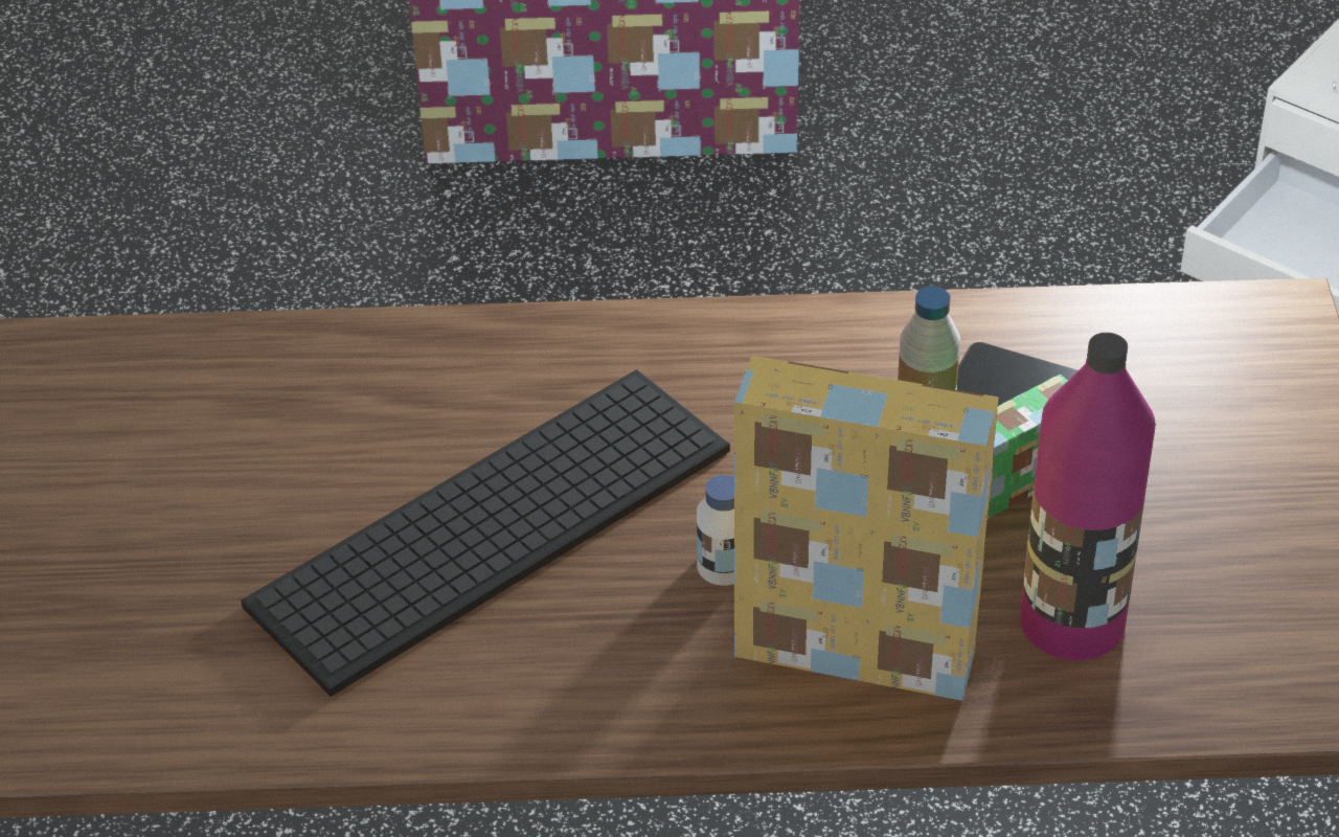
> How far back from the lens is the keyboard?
2.31 m
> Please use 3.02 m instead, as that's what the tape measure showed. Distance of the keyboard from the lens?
3.02 m
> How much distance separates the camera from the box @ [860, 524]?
2.72 m
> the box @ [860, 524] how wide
0.26 m
